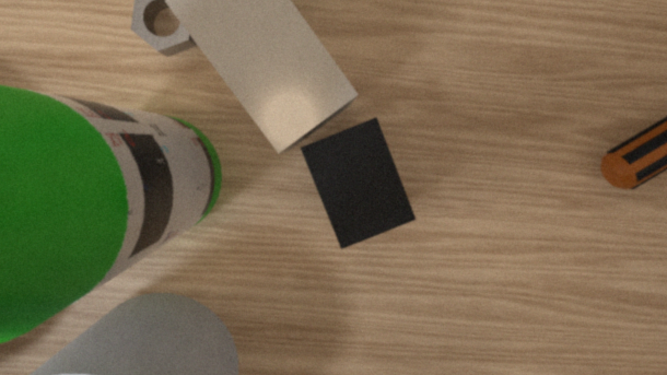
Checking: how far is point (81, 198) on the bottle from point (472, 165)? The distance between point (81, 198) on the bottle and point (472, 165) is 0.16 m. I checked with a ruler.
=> 0.16 m
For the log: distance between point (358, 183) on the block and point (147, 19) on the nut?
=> 0.11 m
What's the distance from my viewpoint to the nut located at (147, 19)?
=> 0.184 m
